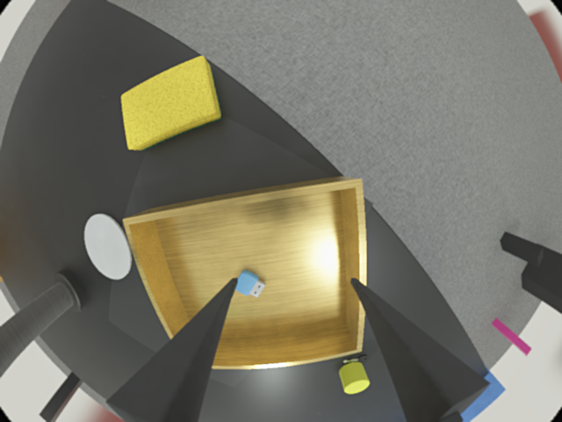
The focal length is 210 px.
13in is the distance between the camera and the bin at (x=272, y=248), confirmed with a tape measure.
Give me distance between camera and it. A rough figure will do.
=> 13in
